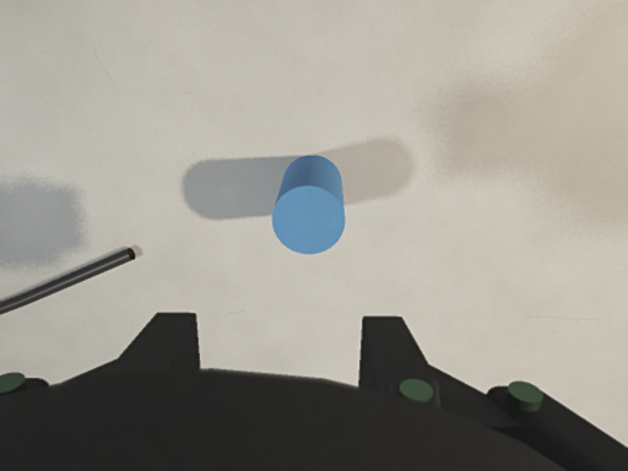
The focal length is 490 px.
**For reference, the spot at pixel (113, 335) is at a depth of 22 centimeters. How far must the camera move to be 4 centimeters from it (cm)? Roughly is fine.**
That comes to 18 centimeters.

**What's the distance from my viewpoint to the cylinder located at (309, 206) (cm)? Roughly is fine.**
15 centimeters.

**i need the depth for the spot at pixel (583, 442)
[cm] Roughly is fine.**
It's 6 centimeters away.

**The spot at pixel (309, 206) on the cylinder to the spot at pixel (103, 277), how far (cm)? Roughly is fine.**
11 centimeters

